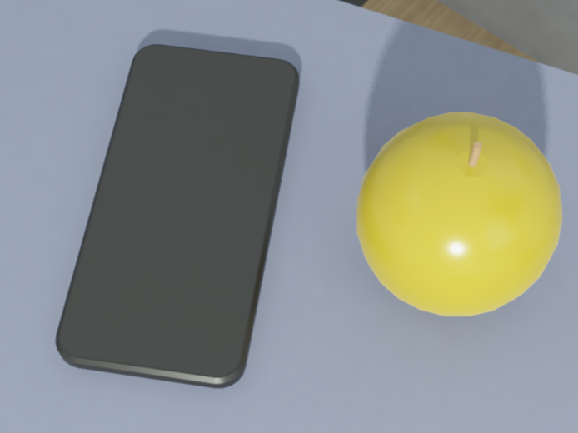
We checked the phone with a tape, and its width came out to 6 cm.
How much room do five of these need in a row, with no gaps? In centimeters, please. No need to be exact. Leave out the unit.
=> 30
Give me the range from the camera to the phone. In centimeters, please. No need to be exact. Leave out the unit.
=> 32
